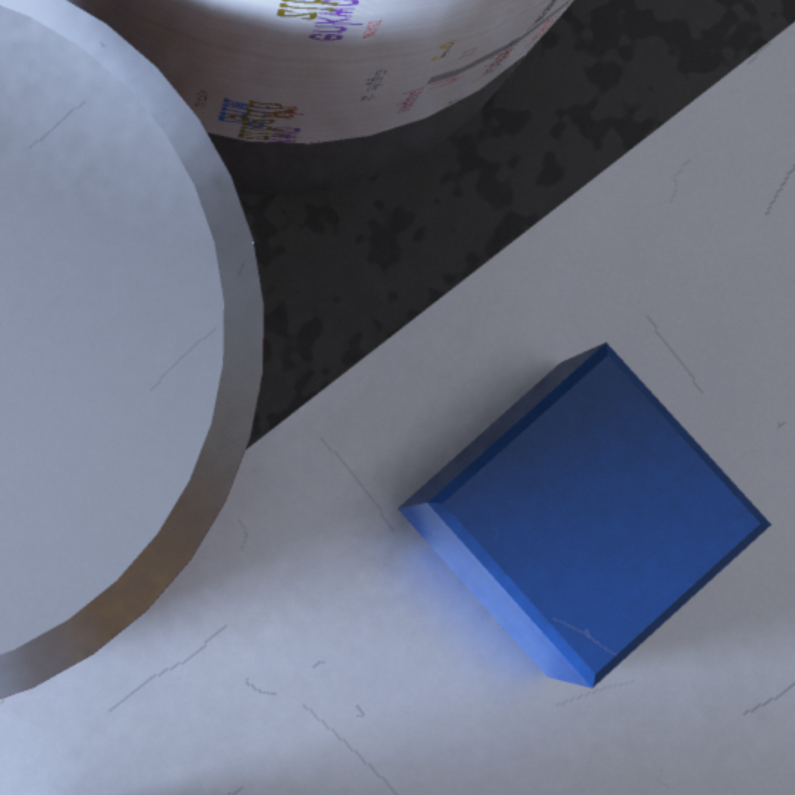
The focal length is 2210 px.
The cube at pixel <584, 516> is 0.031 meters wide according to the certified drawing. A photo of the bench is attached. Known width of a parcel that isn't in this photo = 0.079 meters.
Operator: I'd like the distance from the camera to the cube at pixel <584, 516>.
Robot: 0.241 meters.
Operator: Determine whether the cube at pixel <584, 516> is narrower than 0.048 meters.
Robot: Yes.
